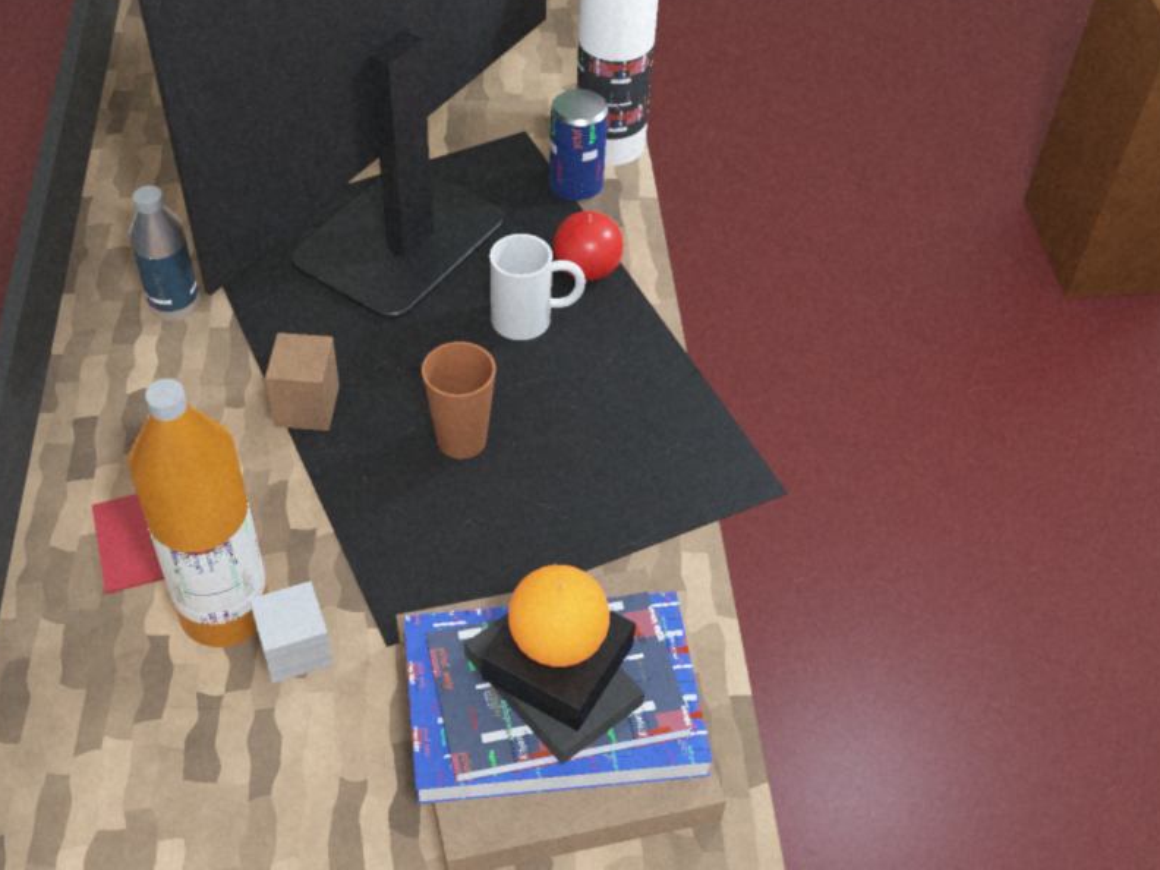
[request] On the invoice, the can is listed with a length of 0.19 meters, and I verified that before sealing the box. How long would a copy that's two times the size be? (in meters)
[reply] It works out to 0.38 meters.
